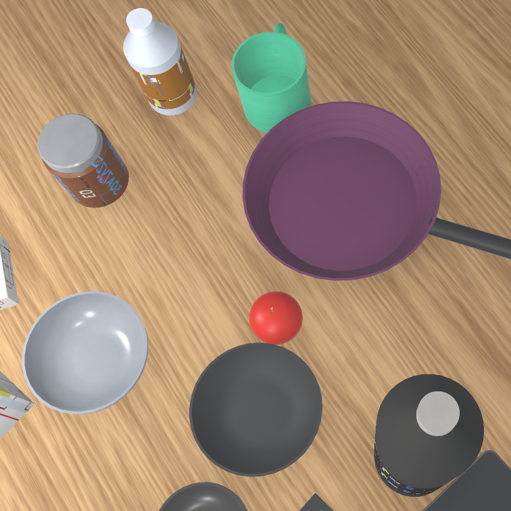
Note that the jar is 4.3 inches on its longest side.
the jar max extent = 4.3 inches.
